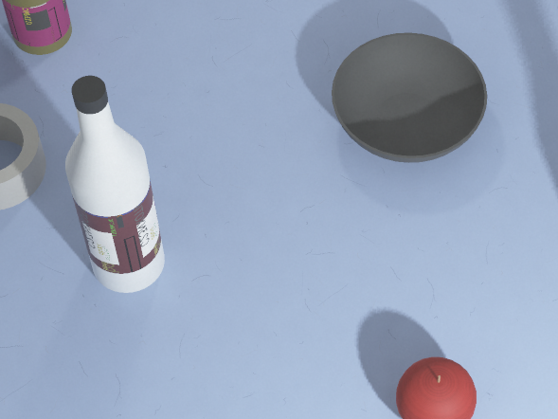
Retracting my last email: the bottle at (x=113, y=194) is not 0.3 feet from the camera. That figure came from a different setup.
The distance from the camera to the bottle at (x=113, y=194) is 4.5 feet.
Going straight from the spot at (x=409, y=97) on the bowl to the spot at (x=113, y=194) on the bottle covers 1.4 feet.
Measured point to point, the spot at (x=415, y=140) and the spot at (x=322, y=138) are 0.3 feet apart.
